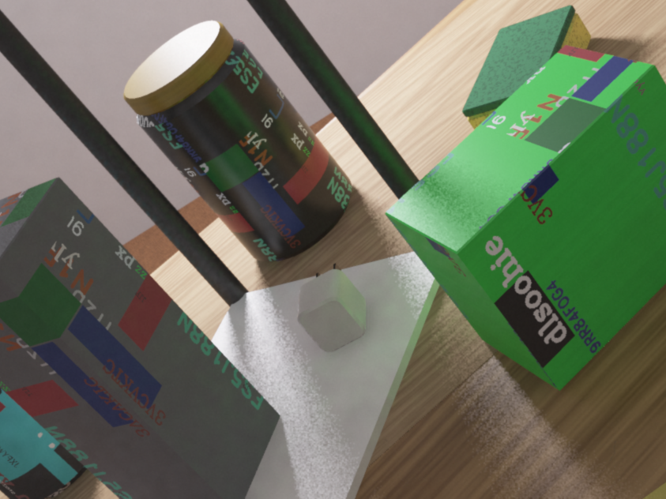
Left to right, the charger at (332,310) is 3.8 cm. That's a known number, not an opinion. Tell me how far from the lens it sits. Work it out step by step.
Physical size = 3.8 cm (given)
Opposite edges: (306, 331), (357, 289)
Size in pixels = sqrt((357 - 306)^2 + (331 - 289)^2) = 66 px
Focal length ≈ 1260 px
Distance from the camera = focal length * physical size / size in pixels = 1260 * 3.8 / 66 = 72.5 cm
